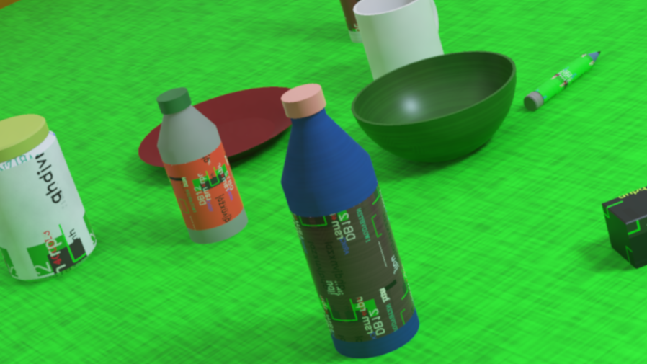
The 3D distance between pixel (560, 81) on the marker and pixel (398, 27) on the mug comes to 0.19 m.
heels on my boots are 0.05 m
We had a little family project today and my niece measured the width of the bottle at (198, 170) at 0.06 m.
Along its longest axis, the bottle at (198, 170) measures 0.16 m.
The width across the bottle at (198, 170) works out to 0.06 m.
